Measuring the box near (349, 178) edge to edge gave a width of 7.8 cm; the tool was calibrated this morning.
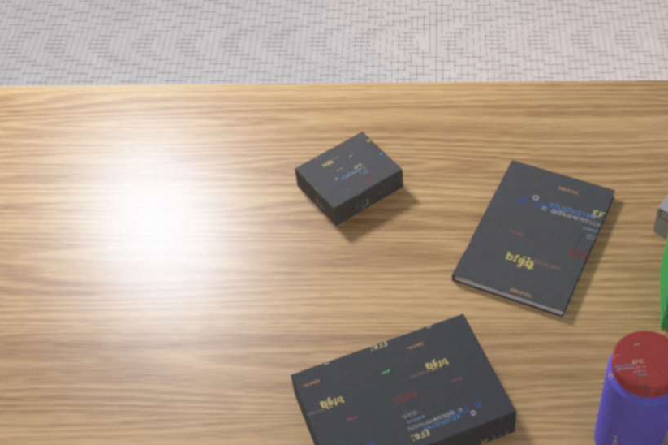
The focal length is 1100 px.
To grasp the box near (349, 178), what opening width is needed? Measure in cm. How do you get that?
True span ≈ 7.8 cm (your figure)
There's nothing to calculate: the width is 7.8 cm.
